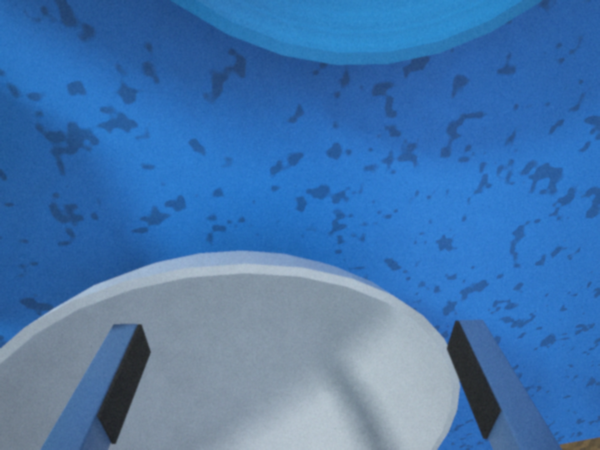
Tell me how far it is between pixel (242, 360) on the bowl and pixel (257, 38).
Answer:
141 mm.
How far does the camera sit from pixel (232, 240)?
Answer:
150 mm.
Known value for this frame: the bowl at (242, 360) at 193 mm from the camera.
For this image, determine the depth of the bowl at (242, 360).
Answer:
193 mm.
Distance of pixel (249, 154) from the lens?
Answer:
142 mm.
